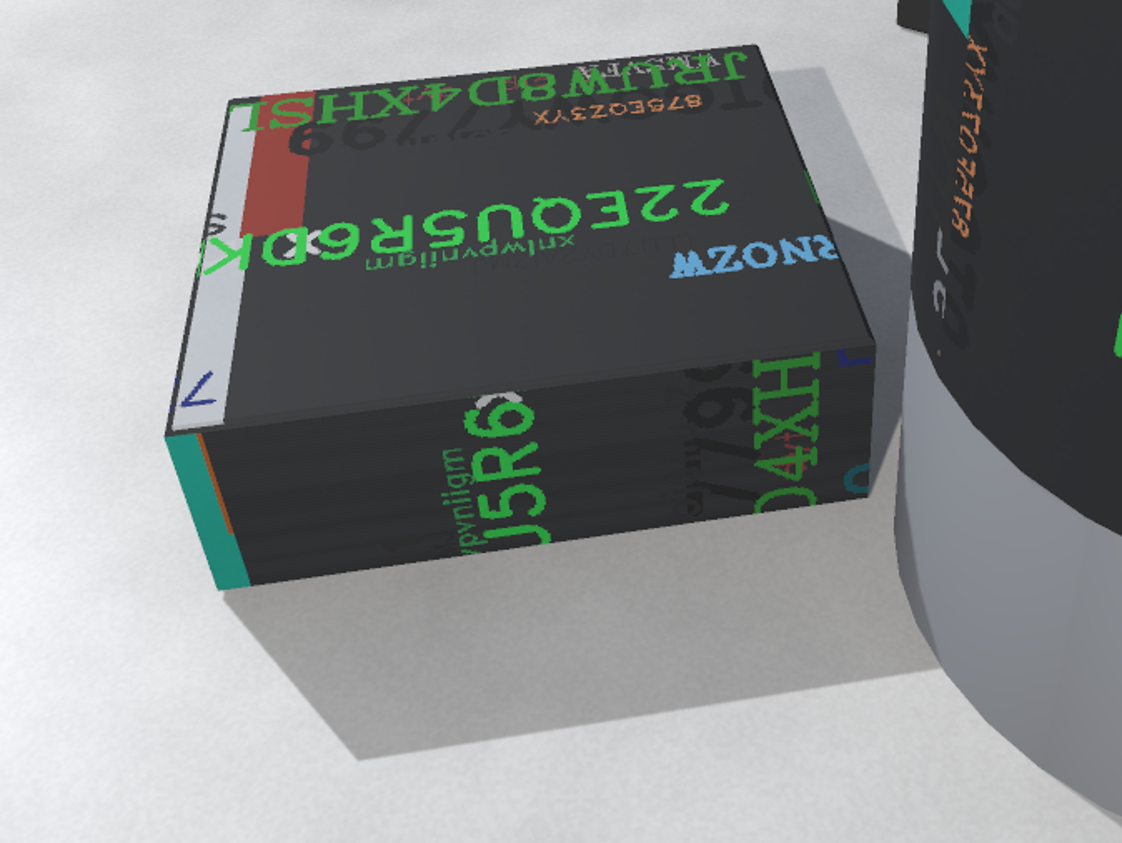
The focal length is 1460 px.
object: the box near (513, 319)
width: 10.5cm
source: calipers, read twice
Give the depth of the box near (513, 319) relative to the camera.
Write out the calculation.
Physical span = 10.5 cm (from the question)
Edge pixels: (180, 351), (841, 256)
Apparent span = sqrt((841 - 180)^2 + (351 - 256)^2) = 668 px
Distance from the camera = focal length * physical span / apparent span = 1460 * 10.5 / 668 = 22.9 cm
